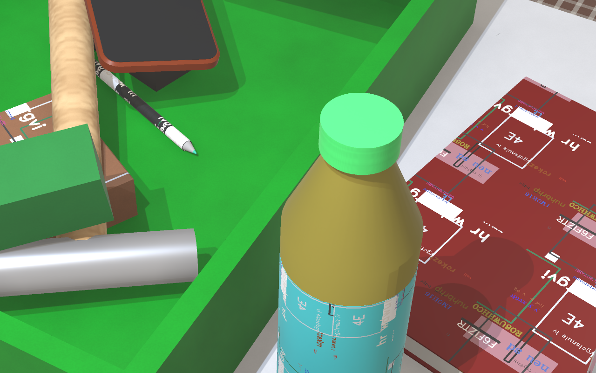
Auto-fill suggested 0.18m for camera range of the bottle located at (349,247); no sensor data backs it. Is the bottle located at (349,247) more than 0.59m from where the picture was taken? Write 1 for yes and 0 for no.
0
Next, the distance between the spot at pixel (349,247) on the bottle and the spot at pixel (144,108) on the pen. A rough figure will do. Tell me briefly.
Around 0.27m.
